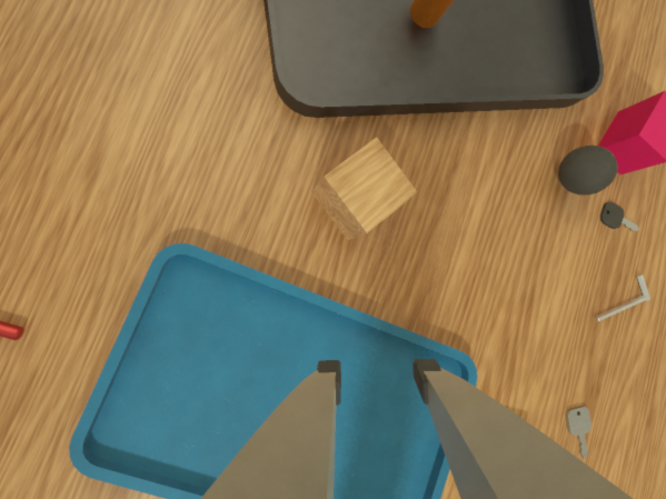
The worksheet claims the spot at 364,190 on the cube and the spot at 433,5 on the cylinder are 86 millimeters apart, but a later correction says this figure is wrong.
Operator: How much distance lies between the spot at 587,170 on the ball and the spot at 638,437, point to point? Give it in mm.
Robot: 252 millimeters
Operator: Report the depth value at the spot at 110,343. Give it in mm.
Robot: 261 millimeters
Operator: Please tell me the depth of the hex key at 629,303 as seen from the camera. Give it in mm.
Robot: 360 millimeters
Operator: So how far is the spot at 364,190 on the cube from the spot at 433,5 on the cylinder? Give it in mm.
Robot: 172 millimeters
